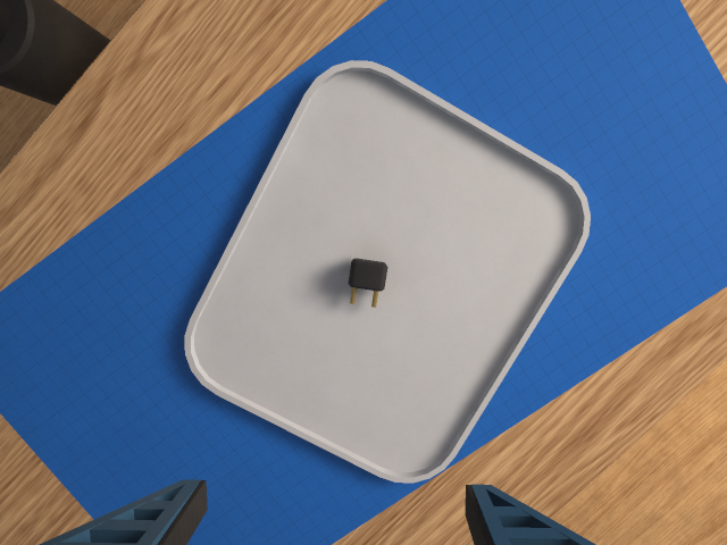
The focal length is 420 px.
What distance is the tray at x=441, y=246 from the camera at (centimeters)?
Close to 37.6 cm.
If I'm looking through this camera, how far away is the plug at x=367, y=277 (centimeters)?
The camera is 35.7 cm from the plug at x=367, y=277.
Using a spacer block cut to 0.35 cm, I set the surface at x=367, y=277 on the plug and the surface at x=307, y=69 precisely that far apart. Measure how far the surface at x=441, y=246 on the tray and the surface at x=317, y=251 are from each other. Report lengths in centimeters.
Estimated: 11 cm.
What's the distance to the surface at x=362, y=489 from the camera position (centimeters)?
About 41 cm.
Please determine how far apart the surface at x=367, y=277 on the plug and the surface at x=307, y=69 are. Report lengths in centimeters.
That 0.35 cm doesn't fit this picture. I'd estimate 18.2 cm.
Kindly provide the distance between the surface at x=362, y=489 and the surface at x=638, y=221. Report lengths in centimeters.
About 35.6 cm, straight-line.
